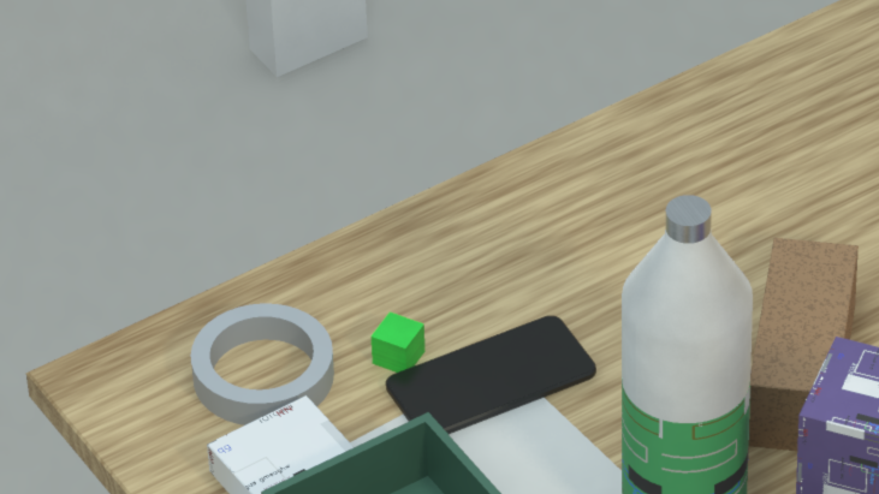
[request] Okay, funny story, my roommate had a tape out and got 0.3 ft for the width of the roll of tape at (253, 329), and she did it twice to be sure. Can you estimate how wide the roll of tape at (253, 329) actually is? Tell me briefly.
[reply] 0.3 ft wide.
